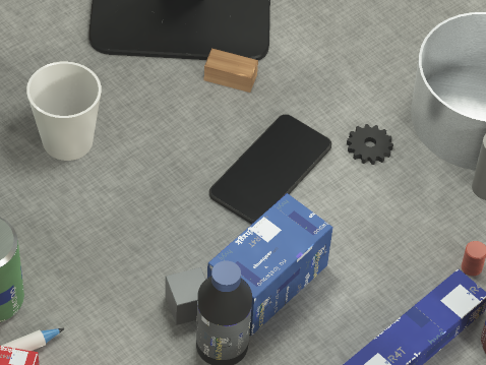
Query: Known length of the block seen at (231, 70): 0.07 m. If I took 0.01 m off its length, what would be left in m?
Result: 0.06 m.
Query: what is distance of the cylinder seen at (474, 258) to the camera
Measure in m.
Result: 2.2 m.
